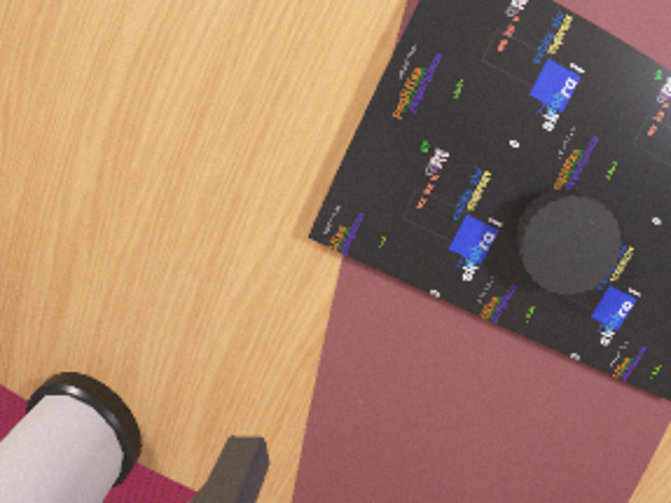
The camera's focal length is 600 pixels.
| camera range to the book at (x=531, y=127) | 29 cm |
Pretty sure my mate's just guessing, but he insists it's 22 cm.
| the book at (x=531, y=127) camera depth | 29 cm |
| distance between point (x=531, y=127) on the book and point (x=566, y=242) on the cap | 6 cm |
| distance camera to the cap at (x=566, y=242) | 29 cm |
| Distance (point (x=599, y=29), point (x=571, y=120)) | 5 cm |
